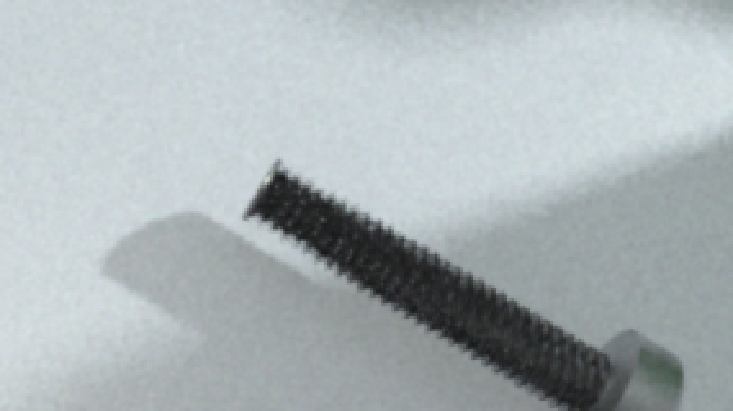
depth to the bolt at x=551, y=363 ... 12 cm
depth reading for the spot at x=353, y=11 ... 14.2 cm
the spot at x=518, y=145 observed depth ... 14.2 cm
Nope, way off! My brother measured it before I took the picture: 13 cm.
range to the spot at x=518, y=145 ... 13 cm
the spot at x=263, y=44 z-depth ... 12.5 cm
